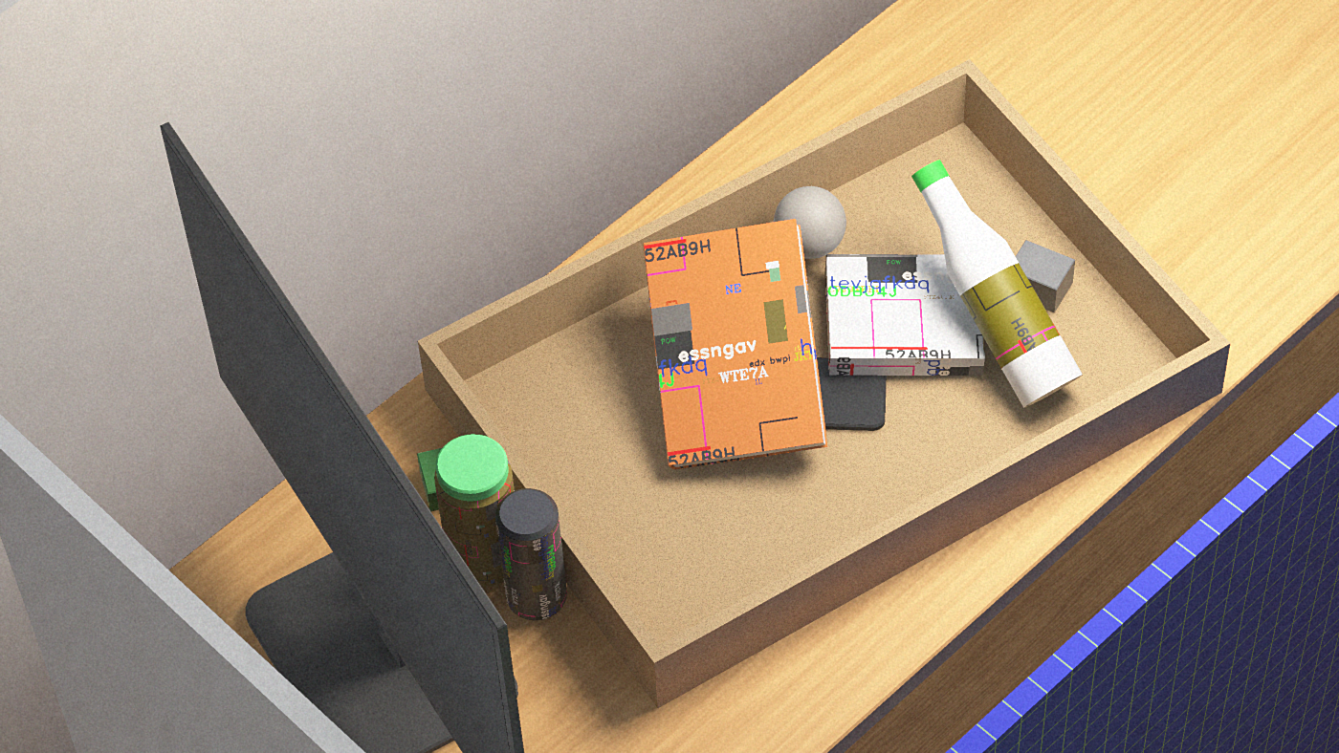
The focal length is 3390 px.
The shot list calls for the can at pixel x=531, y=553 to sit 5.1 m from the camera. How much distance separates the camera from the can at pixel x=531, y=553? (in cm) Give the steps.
Real size ≈ 5.2 cm
Edges: (500, 557), (561, 551)
Size in the image = √((561 − 500)² + (557 − 551)²) = 61 px
Distance = focal length × real size / size in the image = 3390 × 5.2 / 61 = 289.0 cm
